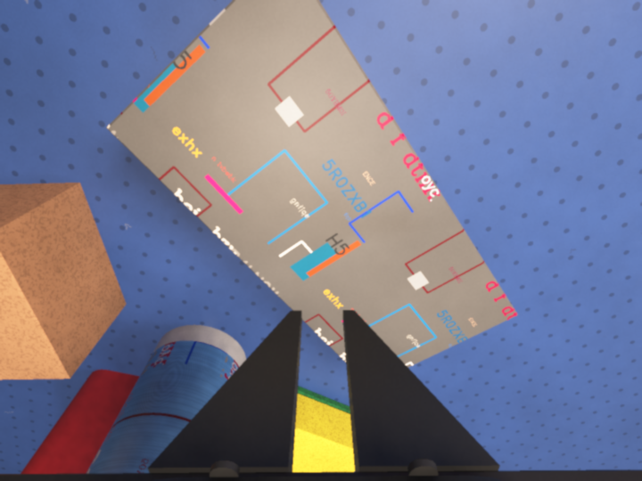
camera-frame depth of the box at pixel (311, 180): 150 millimeters
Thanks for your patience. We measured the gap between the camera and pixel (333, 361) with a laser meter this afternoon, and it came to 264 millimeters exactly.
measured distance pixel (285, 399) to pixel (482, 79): 167 millimeters
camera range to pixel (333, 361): 264 millimeters
